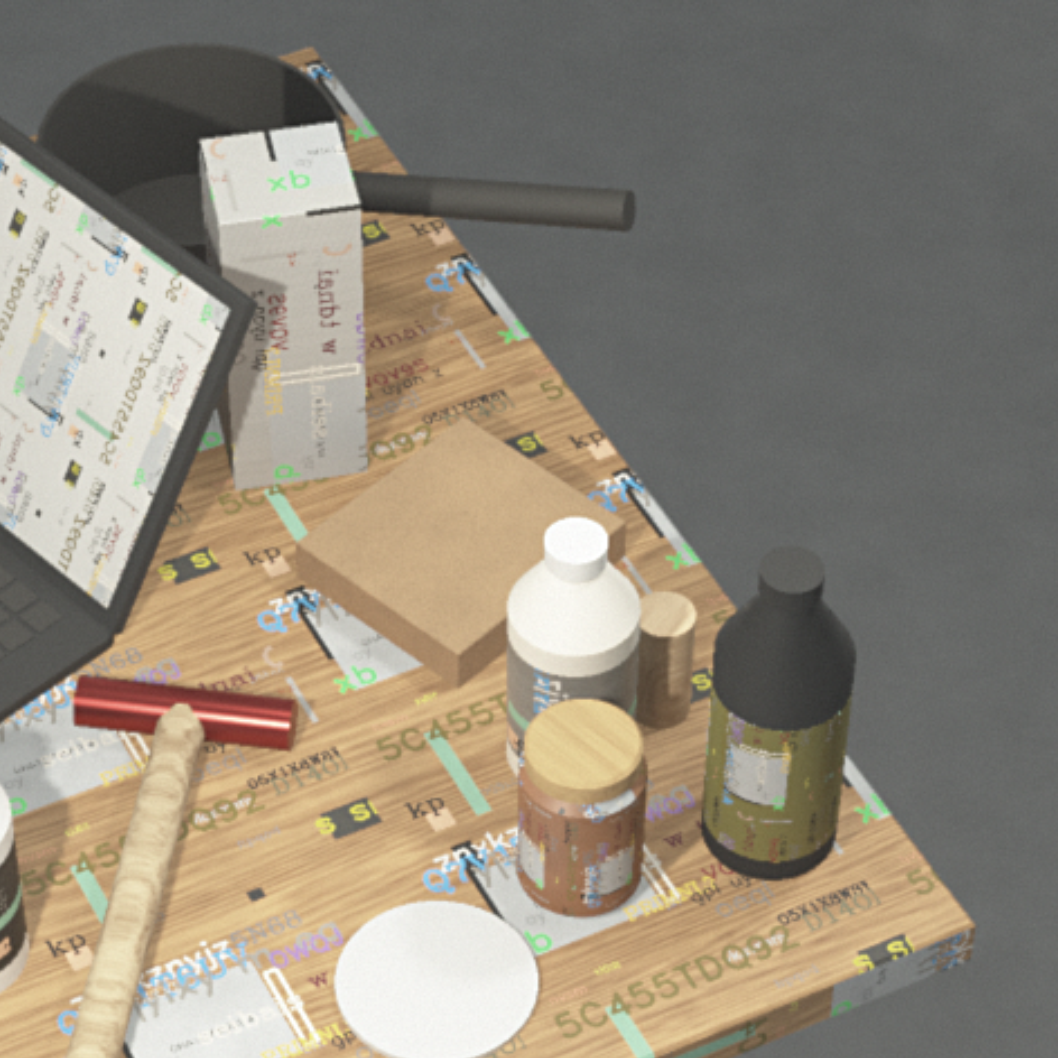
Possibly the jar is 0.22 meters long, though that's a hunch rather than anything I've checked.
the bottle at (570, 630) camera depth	1.84 meters
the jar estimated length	0.11 meters
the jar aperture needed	0.06 meters
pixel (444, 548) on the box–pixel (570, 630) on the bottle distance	0.18 meters
